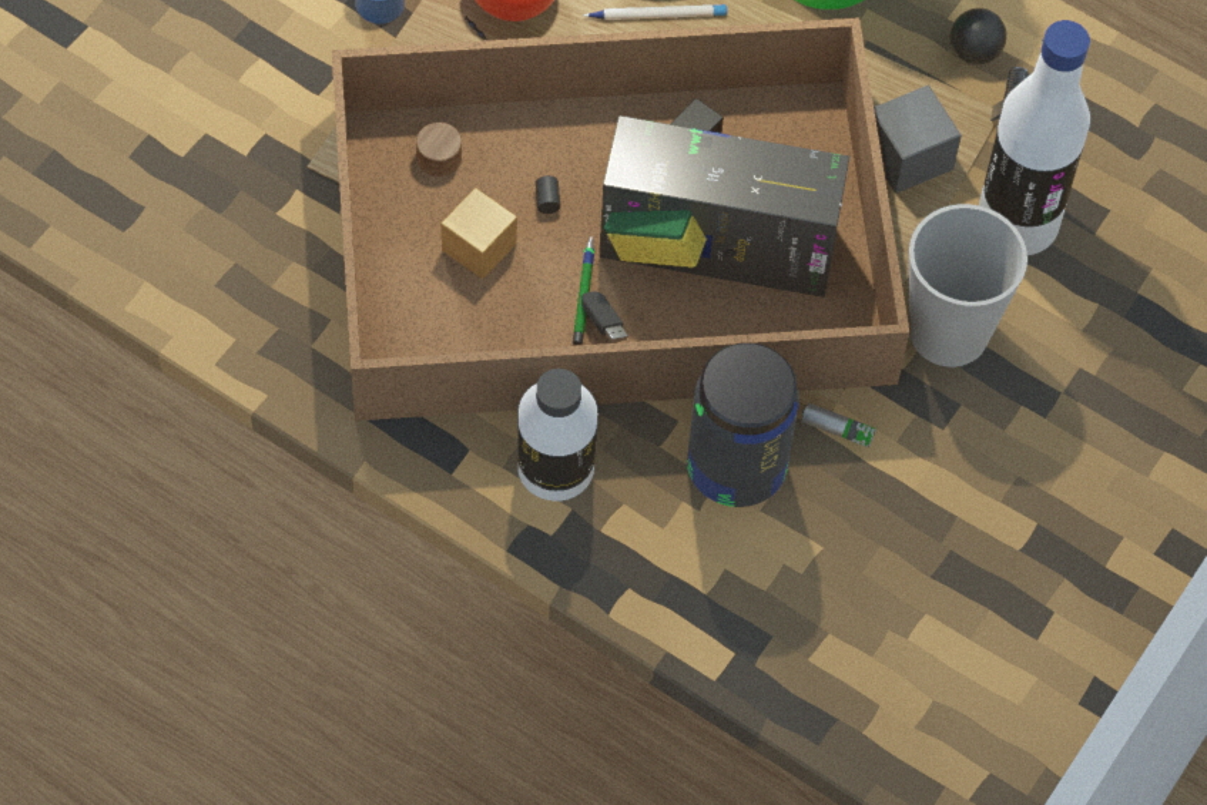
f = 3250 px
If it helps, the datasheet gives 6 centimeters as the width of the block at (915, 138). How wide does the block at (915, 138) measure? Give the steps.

True size = 6.0 cm (your figure)
So the width is 6.0 cm.
